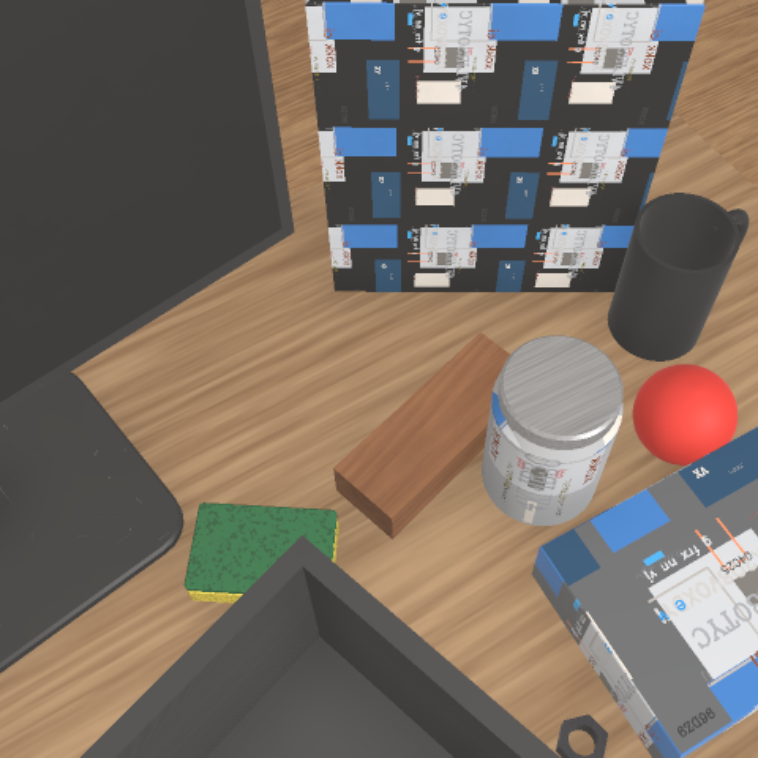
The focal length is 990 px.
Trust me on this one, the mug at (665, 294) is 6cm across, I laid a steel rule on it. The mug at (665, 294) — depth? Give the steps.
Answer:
Real size ≈ 6.0 cm (from the question)
Edge pixels: (624, 261), (718, 292)
Apparent size = sqrt((718 - 624)^2 + (292 - 261)^2) = 99 px
Depth = focal length * real size / apparent size = 990 * 6.0 / 99 = 60.0 cm
